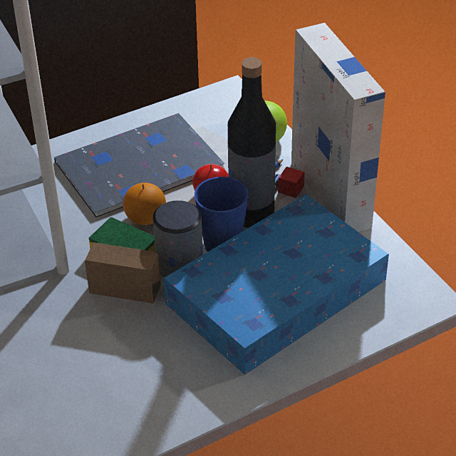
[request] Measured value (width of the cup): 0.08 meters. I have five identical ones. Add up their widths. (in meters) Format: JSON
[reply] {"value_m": 0.4}
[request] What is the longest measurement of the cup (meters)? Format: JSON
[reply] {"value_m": 0.12}
